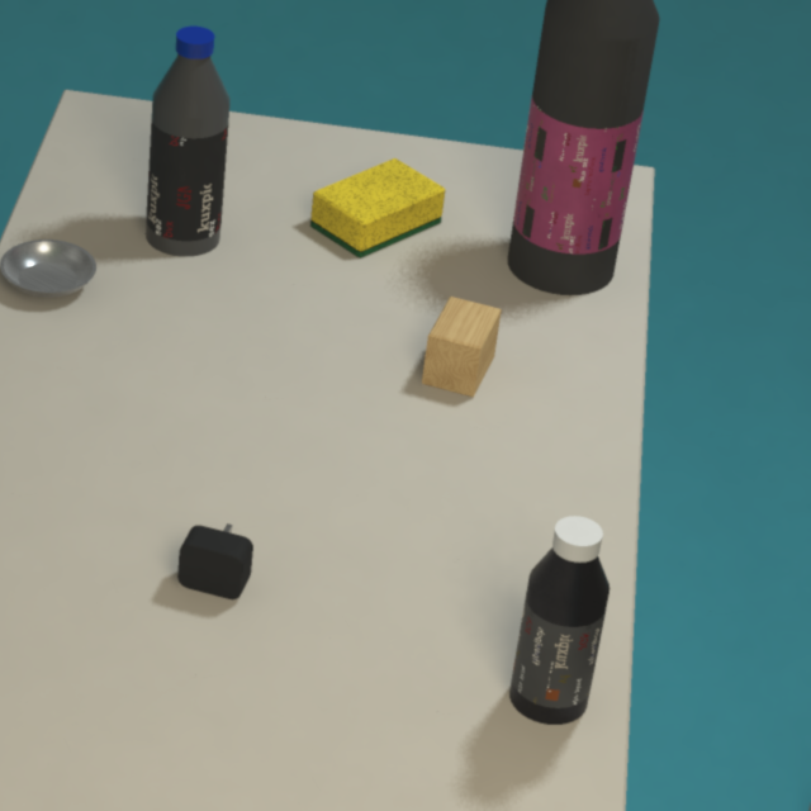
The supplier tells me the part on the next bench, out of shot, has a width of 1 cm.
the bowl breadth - 8 cm.
